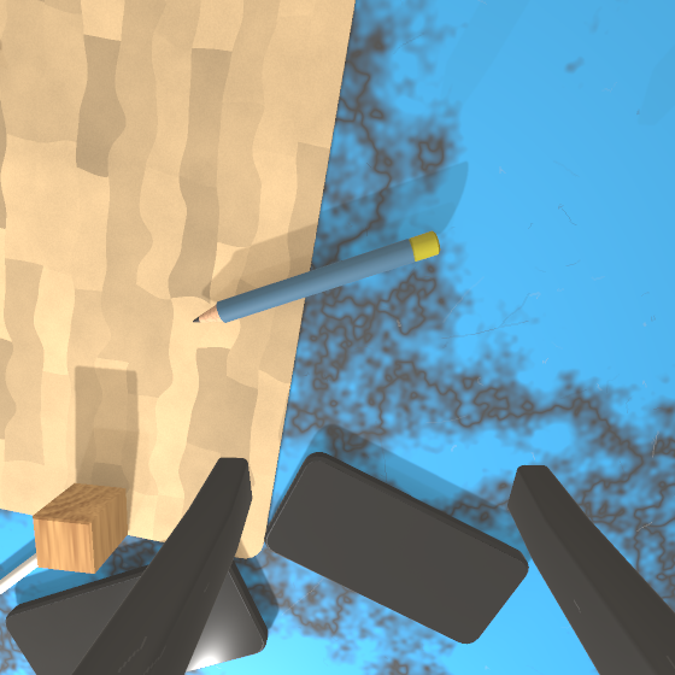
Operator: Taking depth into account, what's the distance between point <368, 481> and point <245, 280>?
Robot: Roughly 12.6 cm.
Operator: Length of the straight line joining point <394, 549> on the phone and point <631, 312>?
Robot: Looks like 17.5 cm.
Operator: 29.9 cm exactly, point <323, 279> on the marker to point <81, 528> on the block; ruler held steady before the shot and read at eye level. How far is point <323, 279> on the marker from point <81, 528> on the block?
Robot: 29.9 cm, going by the figure you gave.
